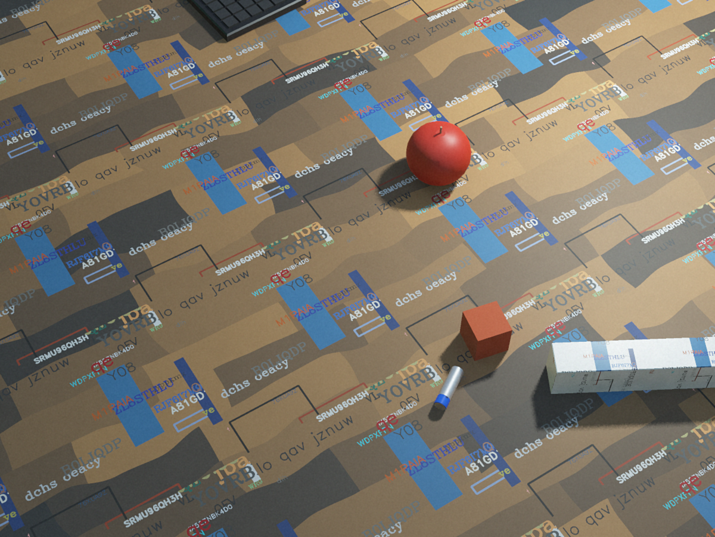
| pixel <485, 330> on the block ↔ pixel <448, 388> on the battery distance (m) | 0.07 |
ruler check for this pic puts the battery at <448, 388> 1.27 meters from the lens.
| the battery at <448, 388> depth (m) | 1.27 |
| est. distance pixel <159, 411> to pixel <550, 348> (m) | 0.42 |
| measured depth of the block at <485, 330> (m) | 1.28 |
